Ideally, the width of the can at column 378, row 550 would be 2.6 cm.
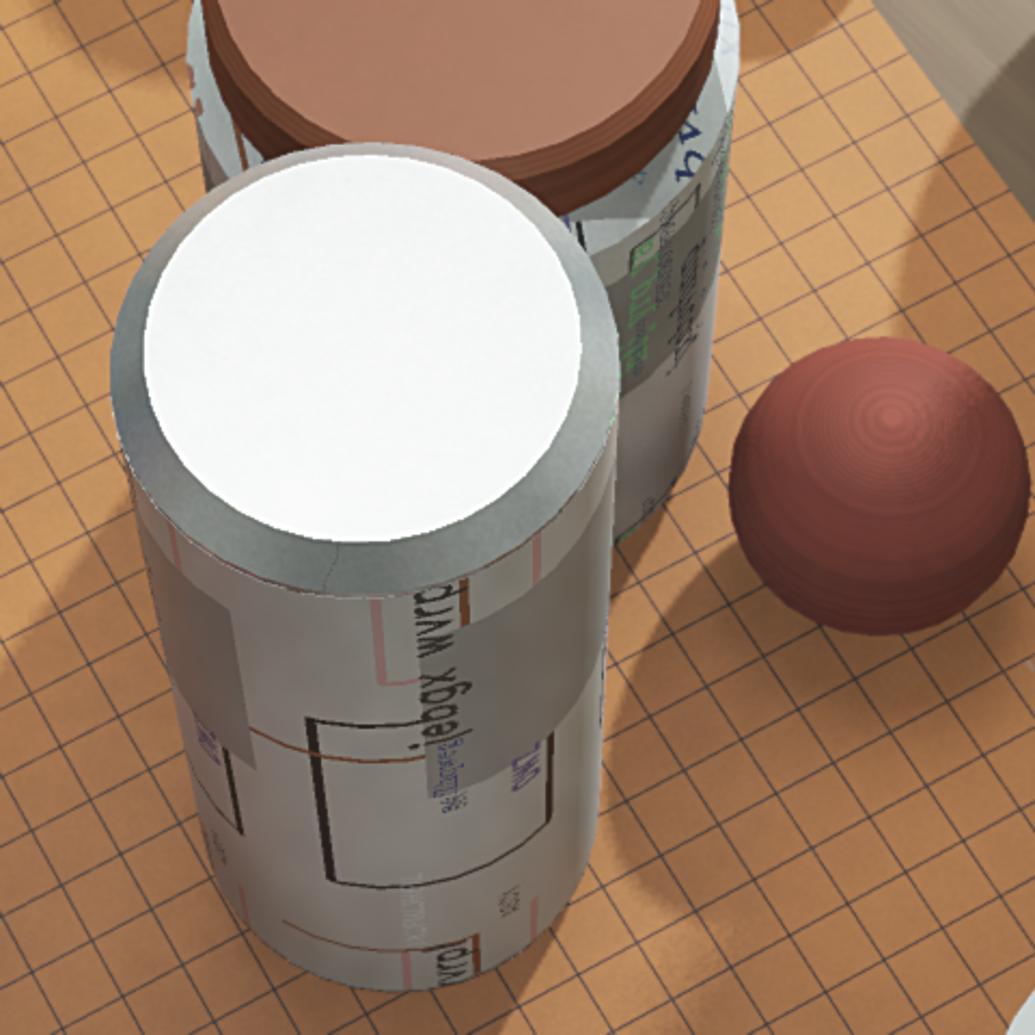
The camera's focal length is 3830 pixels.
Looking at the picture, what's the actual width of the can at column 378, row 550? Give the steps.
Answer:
Depth ≈ 41.6 cm
Edge pixels: (145, 567), (609, 567)
Size in the image = 609 - 145 = 464 px
Physical size = depth * size in the image / focal length = 41.6 * 464 / 3830 = 5.0 cm
